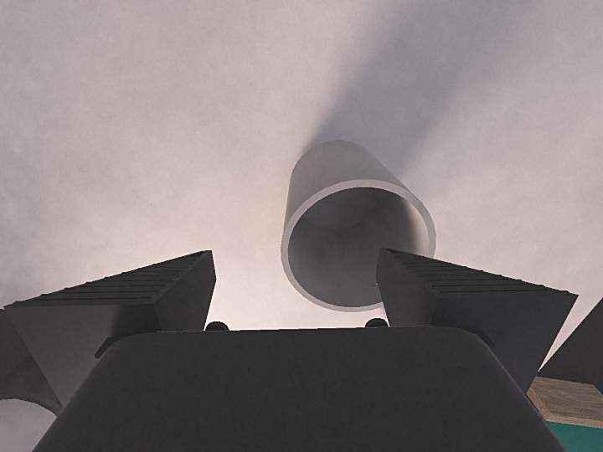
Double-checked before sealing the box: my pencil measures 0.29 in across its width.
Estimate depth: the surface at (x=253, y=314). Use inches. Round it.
10 in
